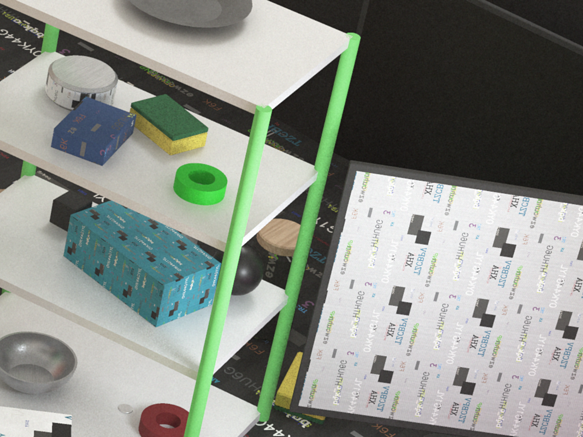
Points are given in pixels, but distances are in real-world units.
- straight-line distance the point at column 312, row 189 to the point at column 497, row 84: 0.5 metres
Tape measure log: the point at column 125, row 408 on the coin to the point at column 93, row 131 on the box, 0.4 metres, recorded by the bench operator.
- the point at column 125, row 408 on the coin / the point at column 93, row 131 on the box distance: 0.4 metres
